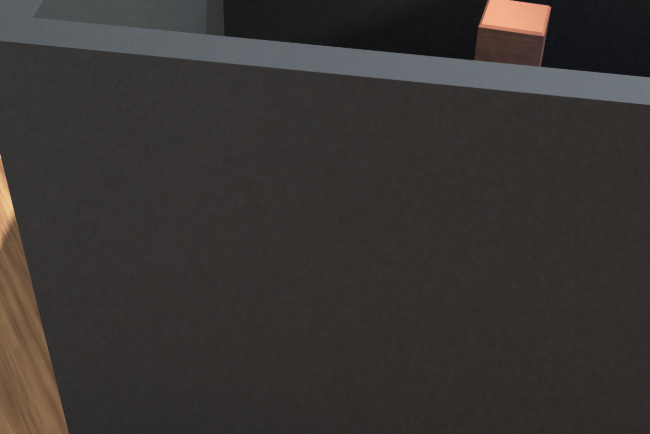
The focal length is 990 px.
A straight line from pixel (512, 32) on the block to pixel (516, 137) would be 23.5 centimetres long.
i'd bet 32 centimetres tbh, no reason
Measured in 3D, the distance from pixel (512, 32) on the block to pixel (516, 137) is 23.5 centimetres.
